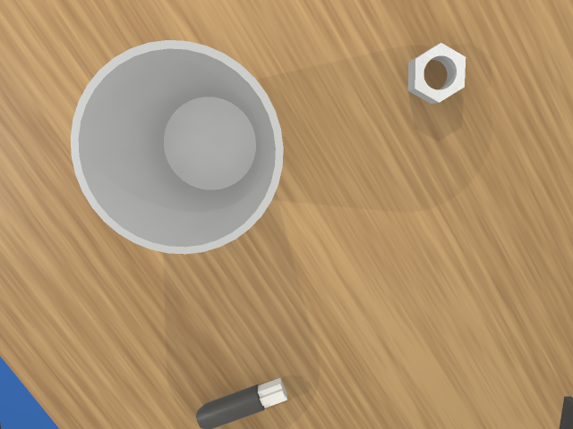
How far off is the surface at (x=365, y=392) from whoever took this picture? Depth: 27.8 centimeters.
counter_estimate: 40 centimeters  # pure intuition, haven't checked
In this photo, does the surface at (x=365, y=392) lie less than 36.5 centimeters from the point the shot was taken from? Yes
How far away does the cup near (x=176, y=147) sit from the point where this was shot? Roughly 24.3 centimeters from the viewpoint.
